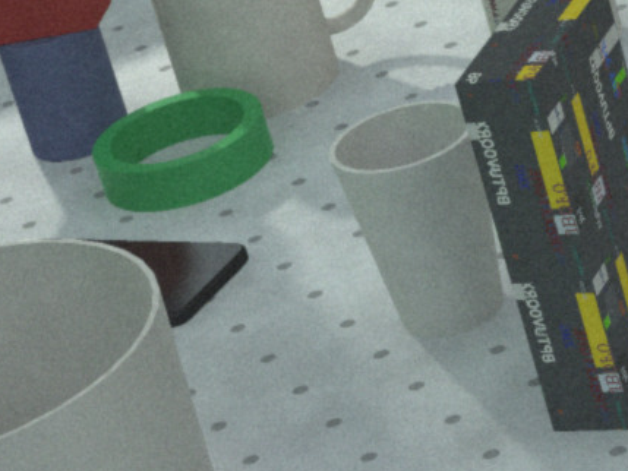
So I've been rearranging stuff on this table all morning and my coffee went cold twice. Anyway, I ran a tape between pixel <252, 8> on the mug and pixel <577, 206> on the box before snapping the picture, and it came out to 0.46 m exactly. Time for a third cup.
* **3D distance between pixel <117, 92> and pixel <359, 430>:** 0.42 m
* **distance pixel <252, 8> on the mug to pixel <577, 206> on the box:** 0.46 m
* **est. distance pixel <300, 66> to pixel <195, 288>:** 0.22 m
